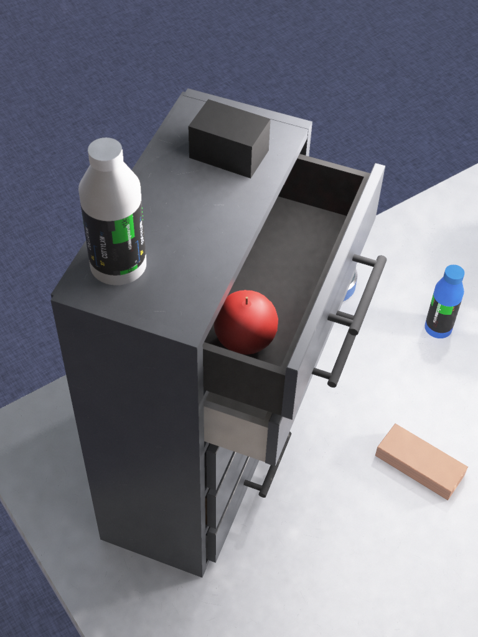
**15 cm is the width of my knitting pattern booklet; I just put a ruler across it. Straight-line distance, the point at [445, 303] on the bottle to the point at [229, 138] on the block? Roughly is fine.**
62 cm

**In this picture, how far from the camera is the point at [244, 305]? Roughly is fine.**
102 cm

